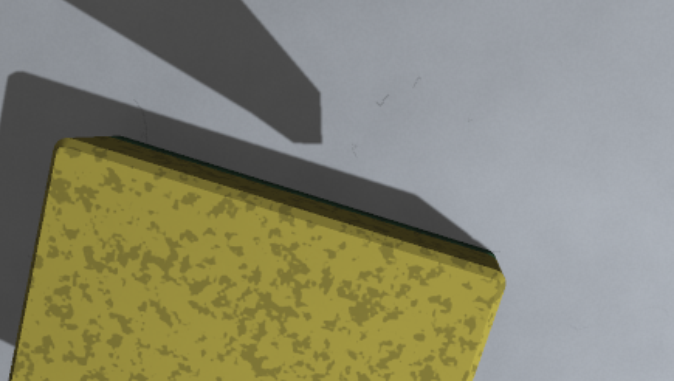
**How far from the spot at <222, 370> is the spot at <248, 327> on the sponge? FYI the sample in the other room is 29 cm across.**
around 1.4 cm

